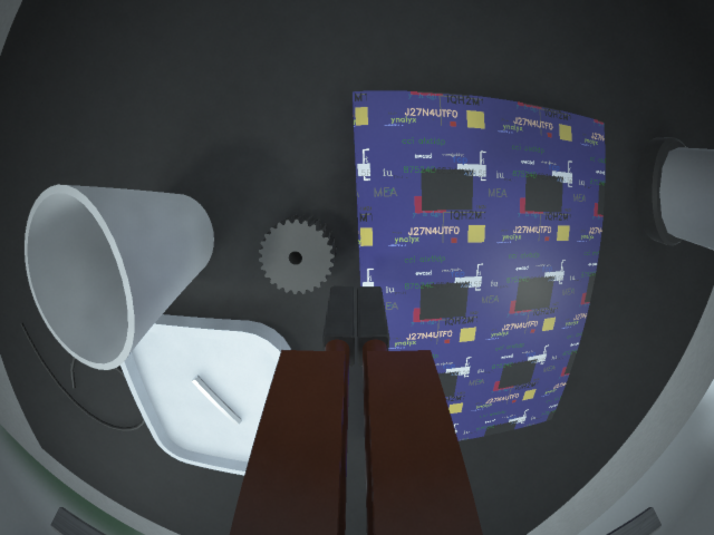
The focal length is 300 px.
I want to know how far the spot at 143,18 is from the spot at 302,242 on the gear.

My estimate is 8 in.

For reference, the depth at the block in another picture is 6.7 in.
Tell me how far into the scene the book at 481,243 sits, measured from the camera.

That's 5.9 in.

